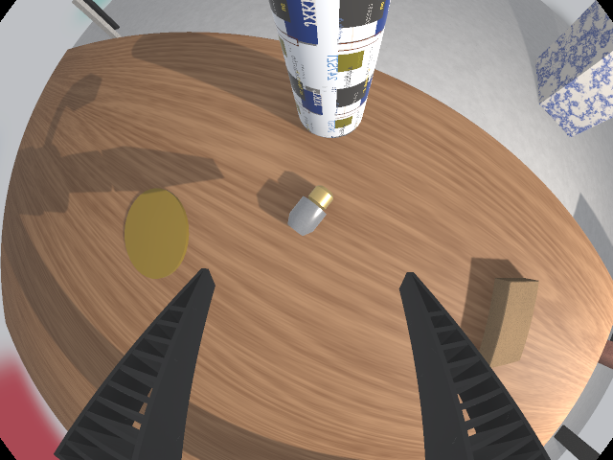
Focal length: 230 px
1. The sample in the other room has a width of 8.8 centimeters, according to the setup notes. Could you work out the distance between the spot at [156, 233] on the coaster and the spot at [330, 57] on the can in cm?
about 19.6 cm
